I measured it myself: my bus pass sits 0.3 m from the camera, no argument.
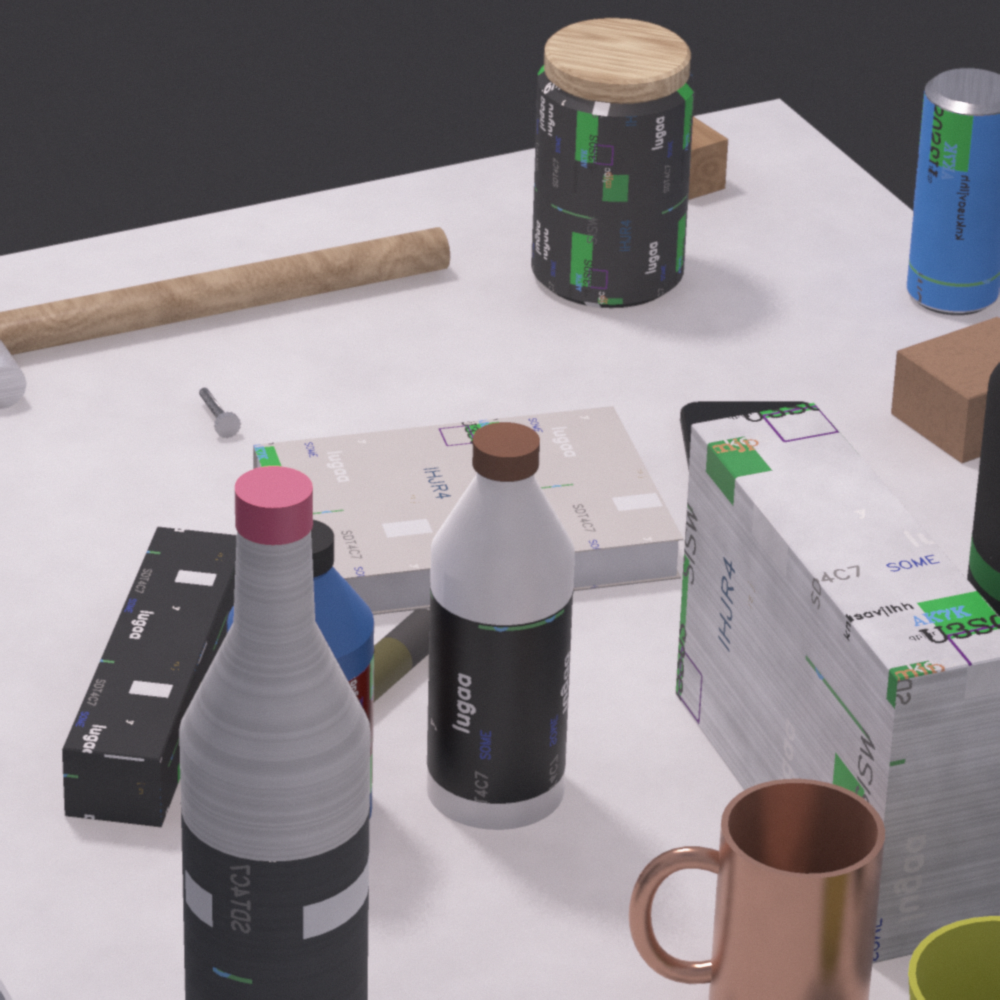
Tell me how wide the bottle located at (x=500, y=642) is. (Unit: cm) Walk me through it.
Distance from the camera: about 178.4 cm
Endpoints: (429, 624), (571, 627)
Apparent size = sqrt((571 - 429)^2 + (627 - 624)^2) = 142 px
Focal length: about 3930 px
Actual size = distance from the camera * apparent size / focal length = 178.4 * 142 / 3930 = 6.4 cm
